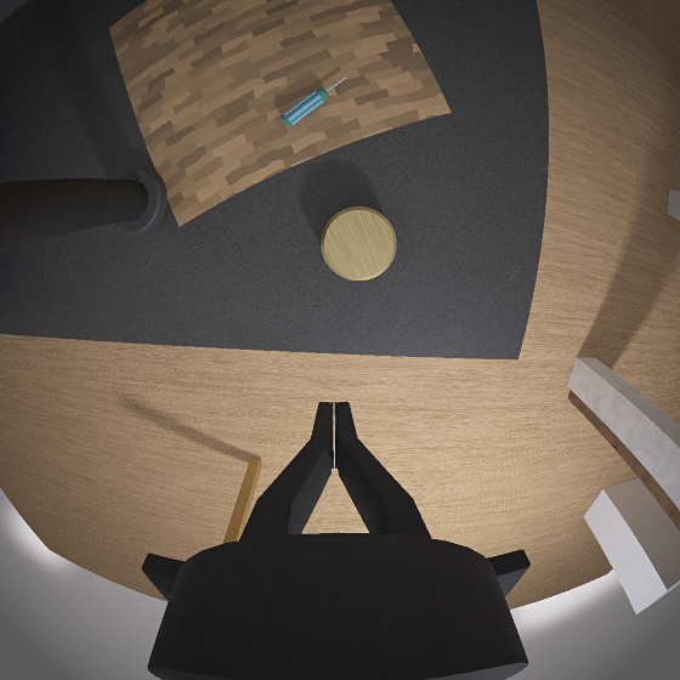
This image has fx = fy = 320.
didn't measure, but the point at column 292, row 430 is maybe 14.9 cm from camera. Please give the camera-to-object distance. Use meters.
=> 1.475 m
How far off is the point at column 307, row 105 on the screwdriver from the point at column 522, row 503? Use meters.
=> 2.387 m
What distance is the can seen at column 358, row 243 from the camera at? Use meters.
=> 0.34 m
